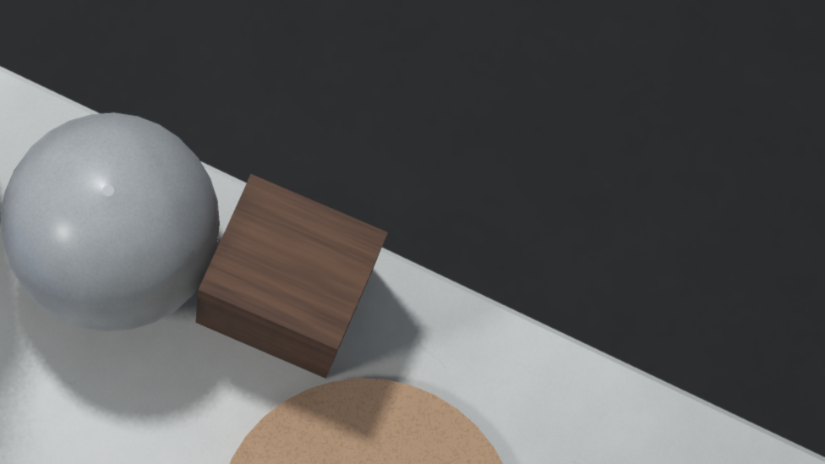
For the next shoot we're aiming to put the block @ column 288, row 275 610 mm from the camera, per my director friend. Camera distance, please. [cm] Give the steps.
Physical size ≈ 4.6 cm
Edge pixels: (218, 245), (357, 305)
Size in the image = √((357 − 218)² + (305 − 245)²) = 151 px
Focal length ≈ 2040 px
Distance = focal length × physical size / size in the image = 2040 × 4.6 / 151 = 62.1 cm
